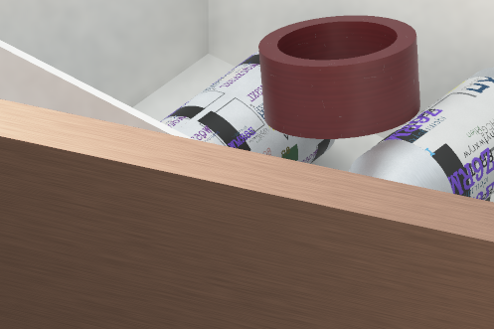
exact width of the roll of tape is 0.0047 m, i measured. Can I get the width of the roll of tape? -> It looks closer to 0.1 m, so I'd double-check that 0.0047 m.
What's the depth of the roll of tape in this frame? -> Roughly 1.39 m
